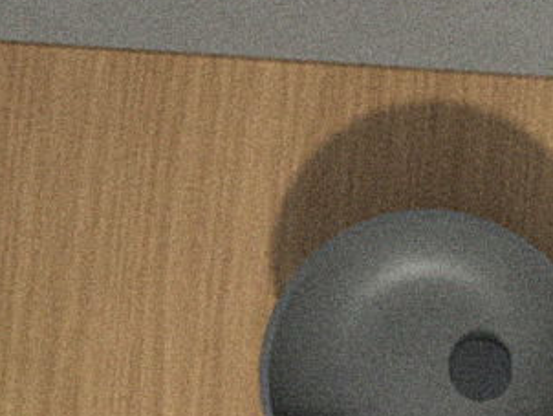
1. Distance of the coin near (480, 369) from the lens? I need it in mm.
221 mm
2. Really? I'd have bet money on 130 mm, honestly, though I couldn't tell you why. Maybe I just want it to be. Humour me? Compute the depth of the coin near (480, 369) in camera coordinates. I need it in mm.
221 mm
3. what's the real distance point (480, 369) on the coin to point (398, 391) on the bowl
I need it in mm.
27 mm
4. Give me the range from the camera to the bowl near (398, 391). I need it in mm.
230 mm
